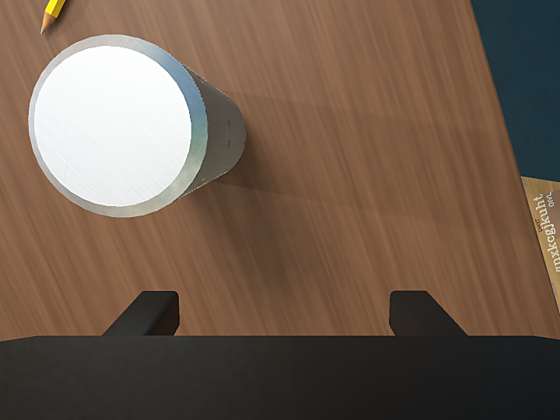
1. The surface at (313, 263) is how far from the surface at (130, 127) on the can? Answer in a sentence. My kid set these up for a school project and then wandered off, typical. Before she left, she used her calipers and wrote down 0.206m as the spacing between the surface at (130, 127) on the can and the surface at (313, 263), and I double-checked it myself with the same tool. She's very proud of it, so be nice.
The stated value is 0.206m.
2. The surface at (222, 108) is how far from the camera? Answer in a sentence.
That's 0.207m.
